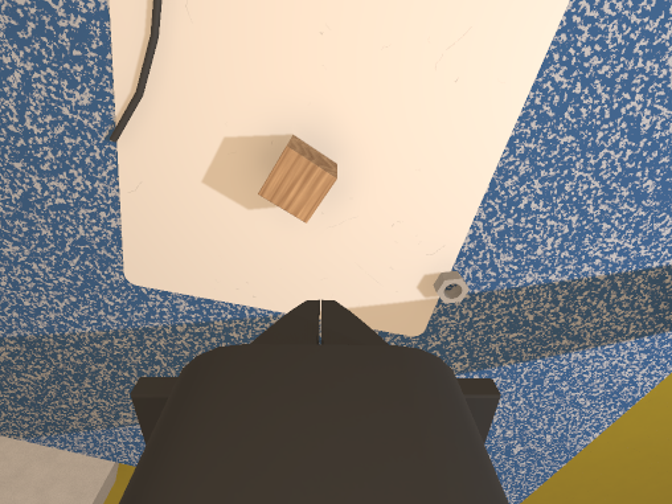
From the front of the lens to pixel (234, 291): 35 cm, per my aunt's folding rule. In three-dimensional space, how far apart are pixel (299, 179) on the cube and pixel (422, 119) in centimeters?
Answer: 10.5cm
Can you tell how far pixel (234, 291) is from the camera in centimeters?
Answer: 35cm
